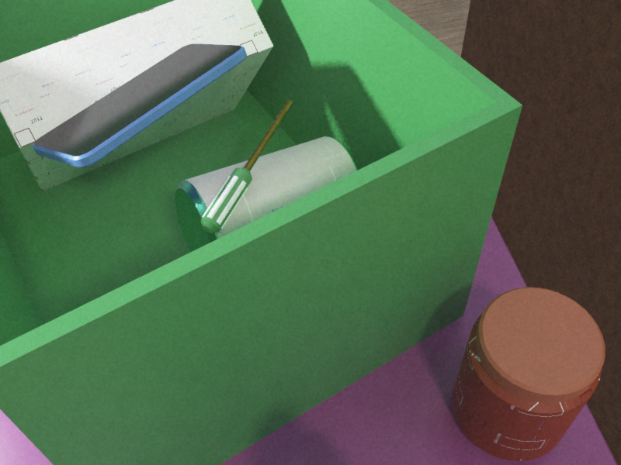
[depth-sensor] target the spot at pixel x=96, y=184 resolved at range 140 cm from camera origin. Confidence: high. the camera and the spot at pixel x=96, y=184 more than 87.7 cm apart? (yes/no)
Yes.
